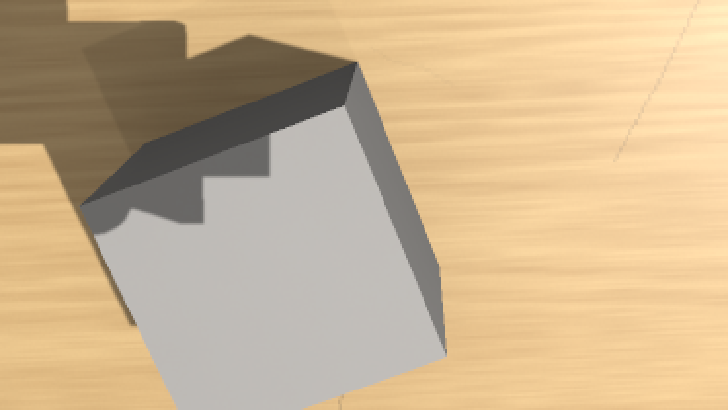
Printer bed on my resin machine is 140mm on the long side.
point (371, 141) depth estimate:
223mm.
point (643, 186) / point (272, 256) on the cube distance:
98mm.
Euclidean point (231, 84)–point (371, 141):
49mm.
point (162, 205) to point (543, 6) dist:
99mm.
